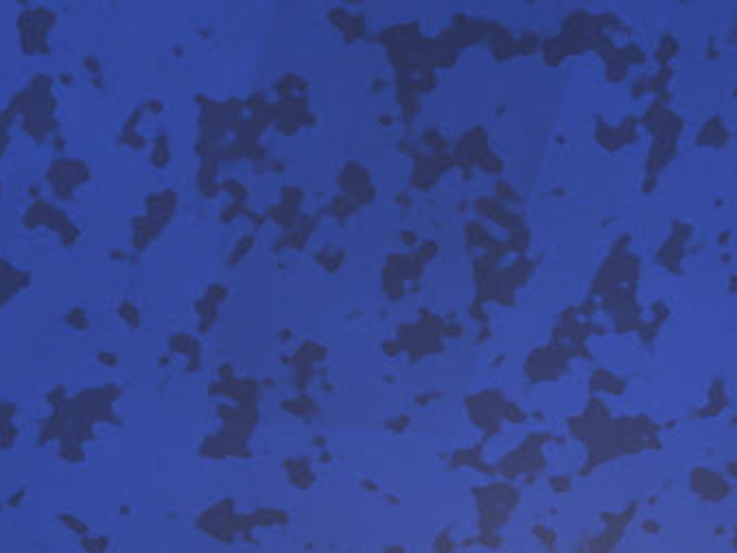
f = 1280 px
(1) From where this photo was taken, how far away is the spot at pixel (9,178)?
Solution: The spot at pixel (9,178) sits about 17 centimeters away.
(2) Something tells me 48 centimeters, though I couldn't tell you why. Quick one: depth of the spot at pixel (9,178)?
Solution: Maybe 17 centimeters.
